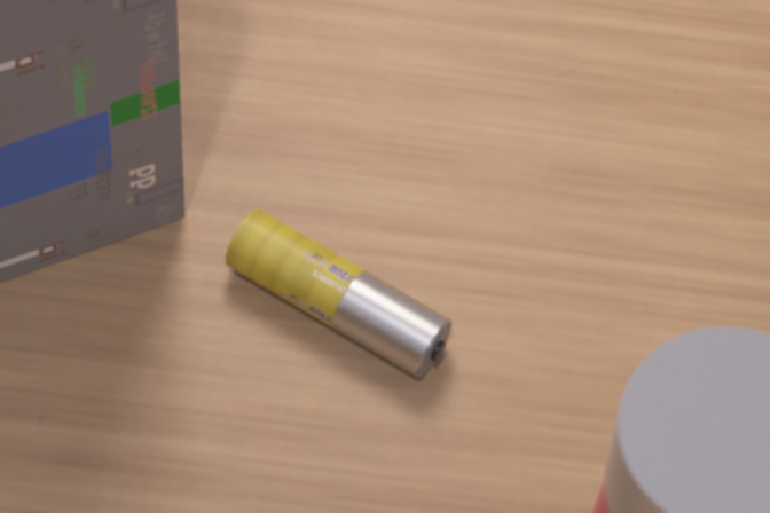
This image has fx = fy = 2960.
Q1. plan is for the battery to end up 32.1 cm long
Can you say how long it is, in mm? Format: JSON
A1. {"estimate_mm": 52}

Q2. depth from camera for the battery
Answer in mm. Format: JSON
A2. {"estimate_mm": 633}

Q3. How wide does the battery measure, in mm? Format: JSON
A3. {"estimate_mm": 14}

